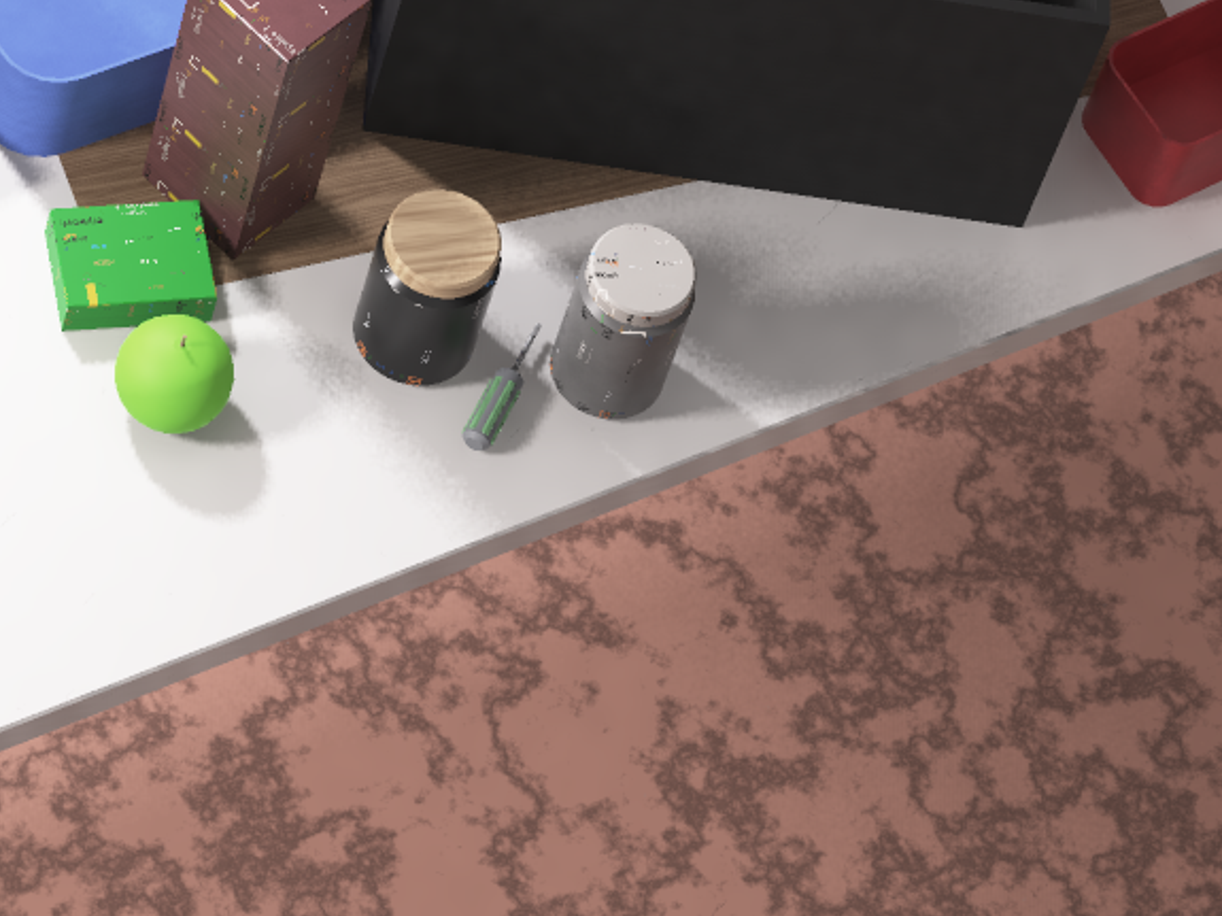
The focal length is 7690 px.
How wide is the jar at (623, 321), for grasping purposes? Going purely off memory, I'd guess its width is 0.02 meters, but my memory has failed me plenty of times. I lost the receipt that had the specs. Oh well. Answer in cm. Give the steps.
Distance from the camera ≈ 438.7 cm
Endpoints: (568, 301), (679, 340)
Size in the image = √((679 − 568)² + (340 − 301)²) = 118 px
Real size = distance from the camera × size in the image / focal length = 438.7 × 118 / 7690 = 6.7 cm
